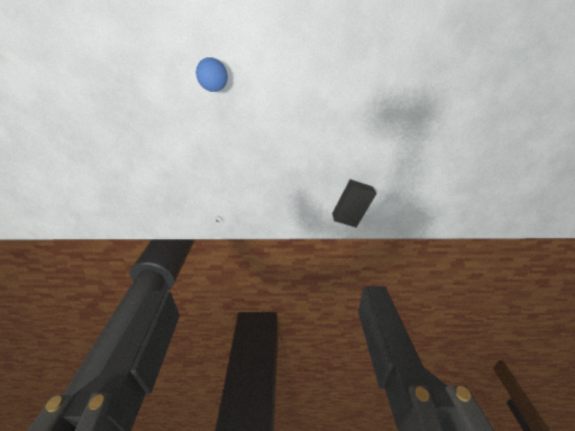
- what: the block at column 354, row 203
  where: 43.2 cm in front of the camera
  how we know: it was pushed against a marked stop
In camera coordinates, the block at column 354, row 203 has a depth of 43.2 cm.
